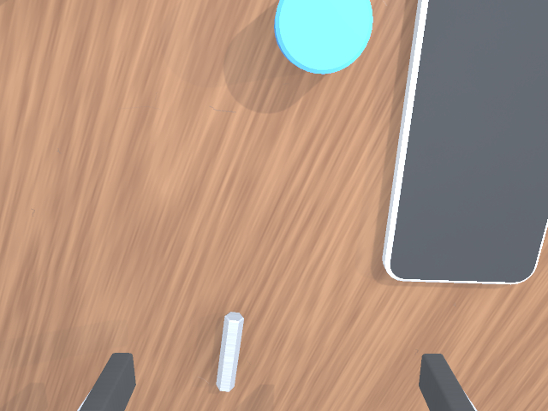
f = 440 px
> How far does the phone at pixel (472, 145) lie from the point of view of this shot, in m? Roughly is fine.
0.19
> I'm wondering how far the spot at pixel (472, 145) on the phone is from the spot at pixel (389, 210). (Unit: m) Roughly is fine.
0.04
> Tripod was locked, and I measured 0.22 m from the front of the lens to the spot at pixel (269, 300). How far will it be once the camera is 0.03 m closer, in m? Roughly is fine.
0.19
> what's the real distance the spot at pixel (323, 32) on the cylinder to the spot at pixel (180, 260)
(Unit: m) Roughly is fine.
0.12
